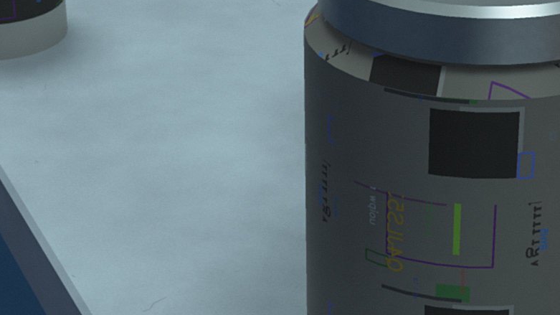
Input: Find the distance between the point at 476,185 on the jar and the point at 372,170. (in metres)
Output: 0.025 metres.
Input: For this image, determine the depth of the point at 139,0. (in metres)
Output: 0.725 metres.
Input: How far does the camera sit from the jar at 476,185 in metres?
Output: 0.387 metres.
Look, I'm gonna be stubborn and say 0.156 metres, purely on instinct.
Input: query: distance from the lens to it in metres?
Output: 0.387 metres.
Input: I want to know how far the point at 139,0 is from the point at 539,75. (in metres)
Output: 0.369 metres.
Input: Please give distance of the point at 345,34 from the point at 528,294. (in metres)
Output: 0.075 metres.
